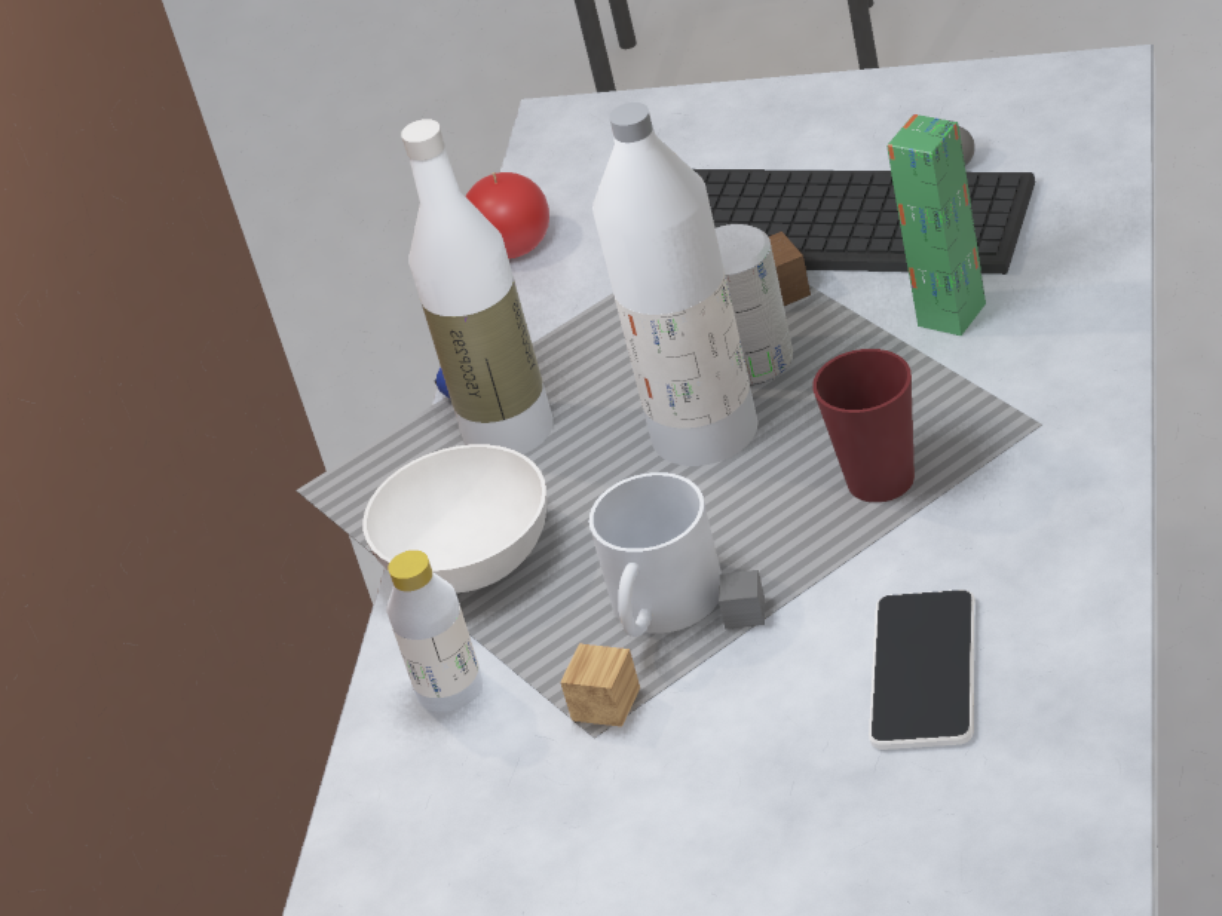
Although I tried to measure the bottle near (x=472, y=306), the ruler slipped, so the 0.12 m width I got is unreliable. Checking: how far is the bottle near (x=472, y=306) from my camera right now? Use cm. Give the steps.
True size ≈ 7.4 cm
Opposite edges: (421, 302), (511, 274)
Size in the image = √((511 - 421)² + (302 - 274)²) = 94 px
Focal length ≈ 2890 px
Depth = focal length × true size / size in the image = 2890 × 7.4 / 94 = 227.5 cm
